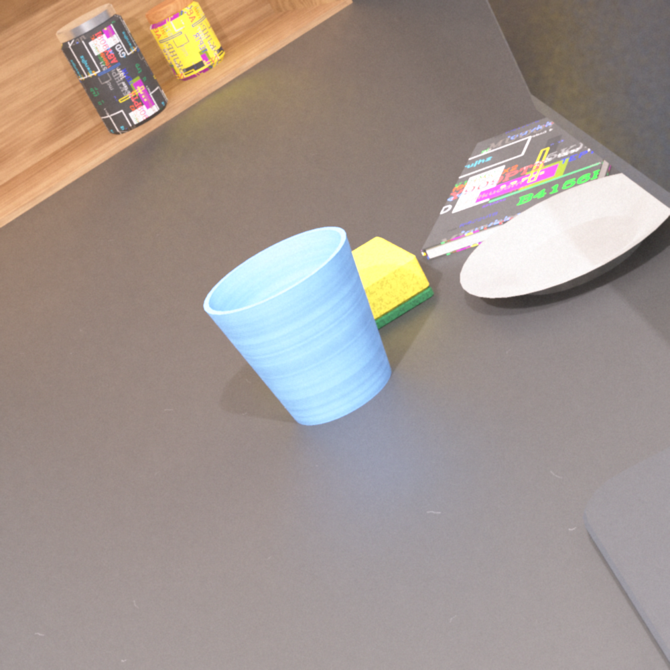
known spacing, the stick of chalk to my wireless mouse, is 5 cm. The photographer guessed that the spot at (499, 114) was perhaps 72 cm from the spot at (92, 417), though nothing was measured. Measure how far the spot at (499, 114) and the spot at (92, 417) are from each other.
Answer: 42 cm
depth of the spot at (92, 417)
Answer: 106 cm
